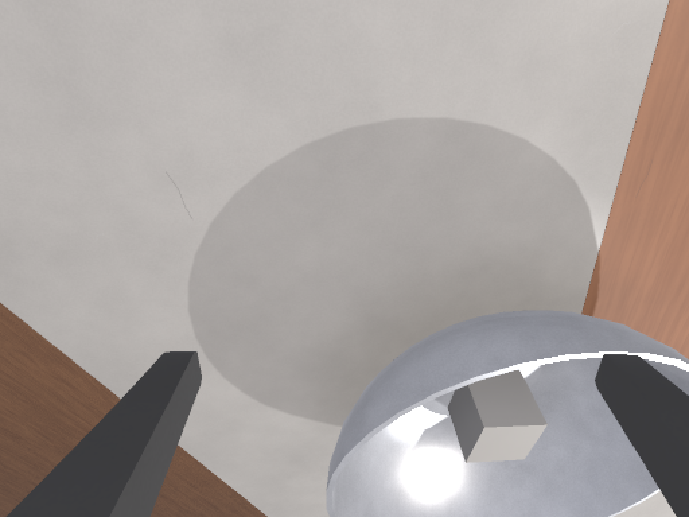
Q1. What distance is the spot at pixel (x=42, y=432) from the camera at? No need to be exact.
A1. 167 cm.

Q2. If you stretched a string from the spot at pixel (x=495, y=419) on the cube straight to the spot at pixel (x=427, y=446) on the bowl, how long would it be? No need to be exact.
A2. 7 cm.

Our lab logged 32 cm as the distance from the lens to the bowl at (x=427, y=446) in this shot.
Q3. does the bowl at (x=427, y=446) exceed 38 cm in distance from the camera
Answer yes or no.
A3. No.

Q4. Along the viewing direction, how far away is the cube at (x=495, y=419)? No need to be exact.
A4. 26 cm.

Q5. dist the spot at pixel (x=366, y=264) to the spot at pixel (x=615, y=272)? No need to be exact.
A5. 14 cm.

